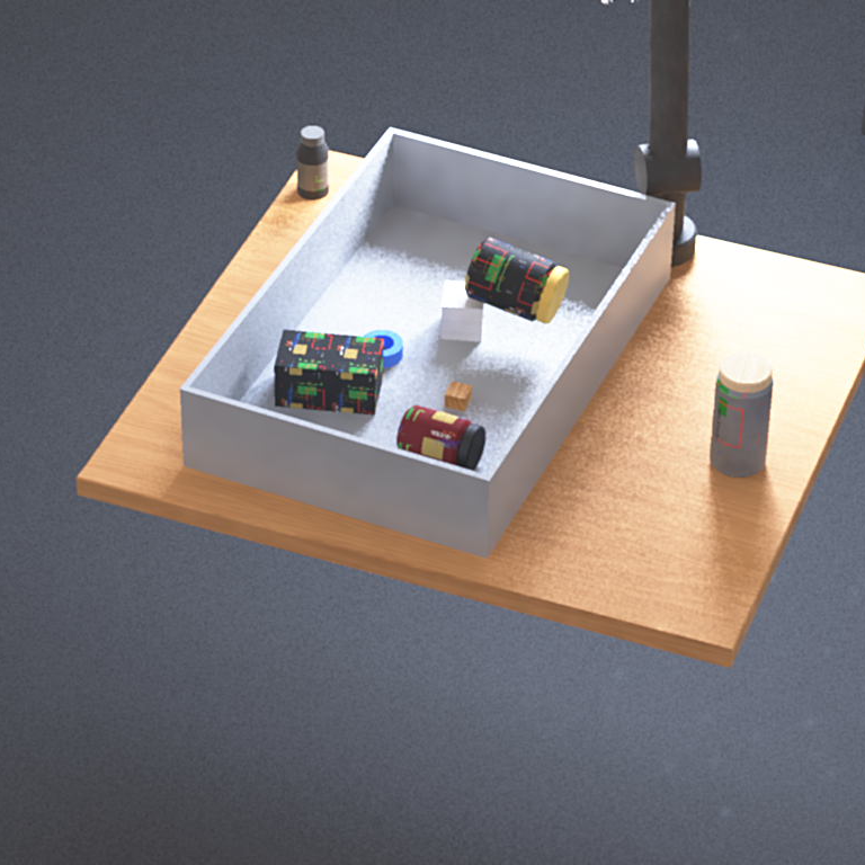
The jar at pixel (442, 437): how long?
0.1m

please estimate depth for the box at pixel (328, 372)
4.13m

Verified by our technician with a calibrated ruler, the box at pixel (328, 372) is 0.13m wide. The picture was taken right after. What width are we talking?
0.13m

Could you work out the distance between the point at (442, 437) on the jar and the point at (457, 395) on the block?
0.13m

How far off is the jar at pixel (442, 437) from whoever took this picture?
3.93m

